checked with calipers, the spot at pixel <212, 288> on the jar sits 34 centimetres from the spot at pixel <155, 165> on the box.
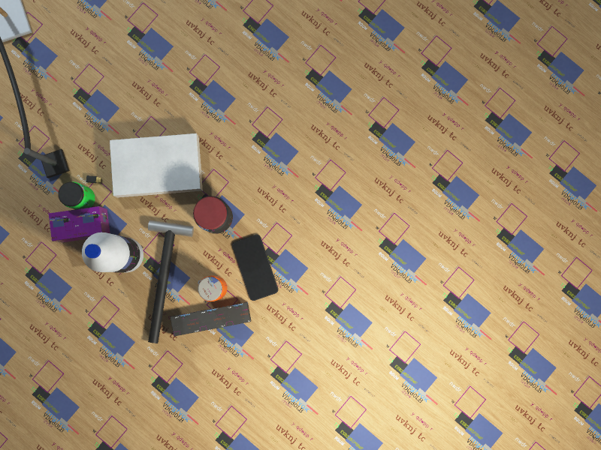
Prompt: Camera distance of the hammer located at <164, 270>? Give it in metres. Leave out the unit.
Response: 1.86

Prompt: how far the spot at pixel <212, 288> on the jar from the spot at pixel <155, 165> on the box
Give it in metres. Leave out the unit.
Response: 0.34

